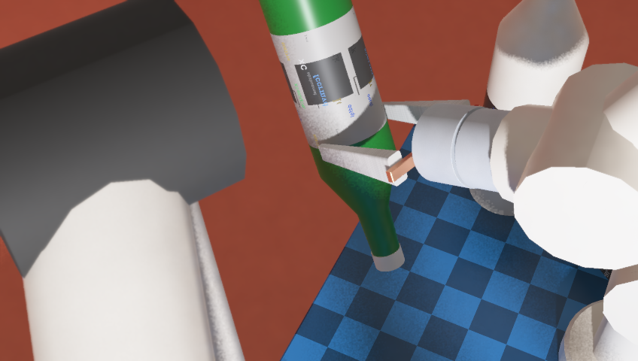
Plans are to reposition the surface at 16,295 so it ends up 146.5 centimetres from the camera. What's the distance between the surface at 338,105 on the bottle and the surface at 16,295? 137.9 centimetres.
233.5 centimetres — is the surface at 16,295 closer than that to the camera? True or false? True.
